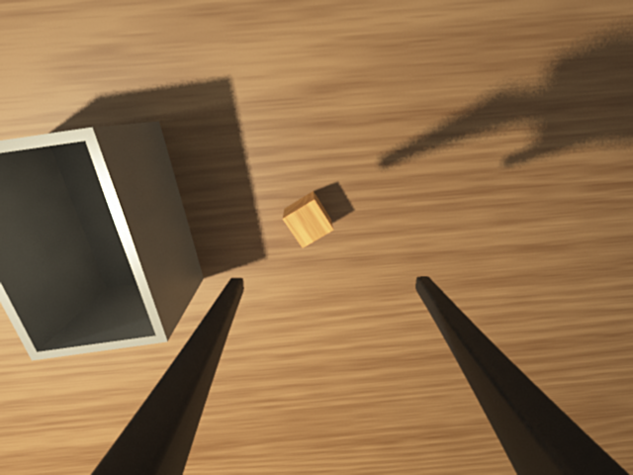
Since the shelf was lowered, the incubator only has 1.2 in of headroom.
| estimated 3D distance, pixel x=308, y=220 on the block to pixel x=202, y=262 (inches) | 4.3 |
